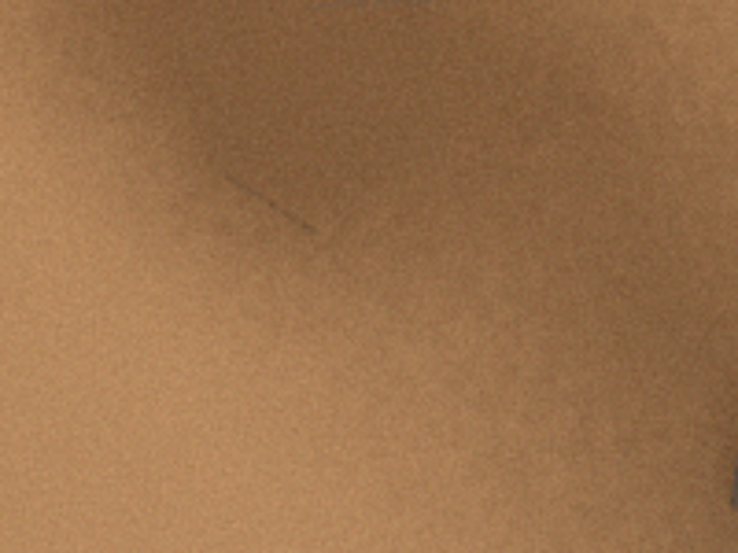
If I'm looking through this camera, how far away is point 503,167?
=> About 26.2 cm.
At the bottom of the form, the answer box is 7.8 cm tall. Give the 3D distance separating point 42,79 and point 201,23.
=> They're about 4 cm apart.
